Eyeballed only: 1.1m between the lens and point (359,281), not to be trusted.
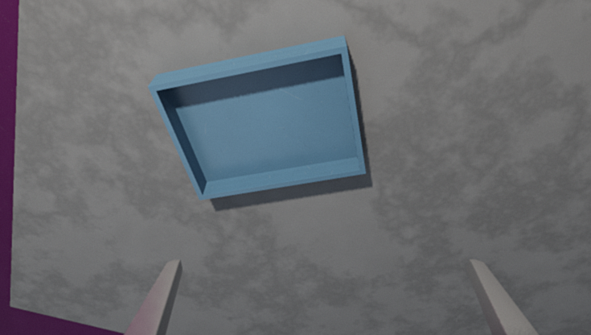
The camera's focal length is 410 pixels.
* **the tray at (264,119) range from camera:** 0.36m
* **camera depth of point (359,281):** 0.49m
